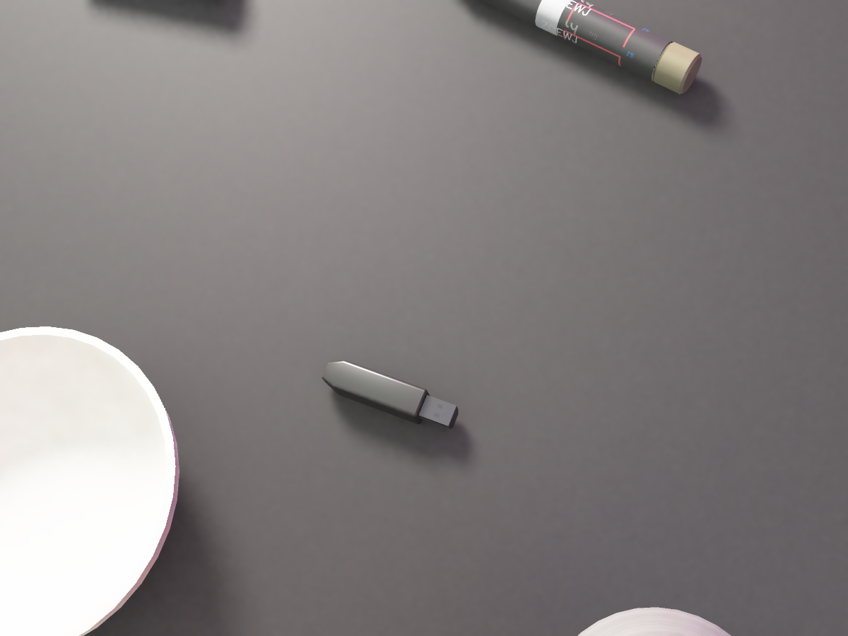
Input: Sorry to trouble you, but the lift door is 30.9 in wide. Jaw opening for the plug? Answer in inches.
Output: 0.5 in
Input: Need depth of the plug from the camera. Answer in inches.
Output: 15.3 in
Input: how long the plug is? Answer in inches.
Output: 2 in
